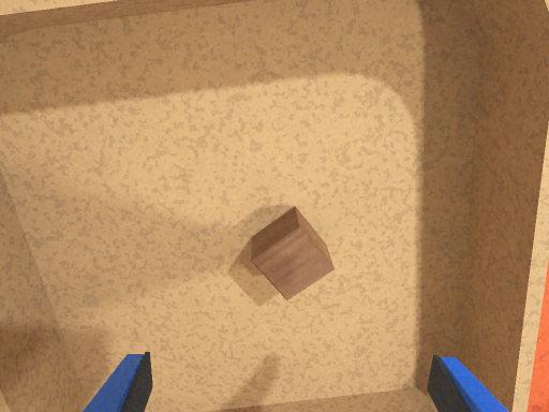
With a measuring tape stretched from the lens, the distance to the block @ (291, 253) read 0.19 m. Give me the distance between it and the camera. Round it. 0.19 m
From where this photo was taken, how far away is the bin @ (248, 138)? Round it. 0.2 m
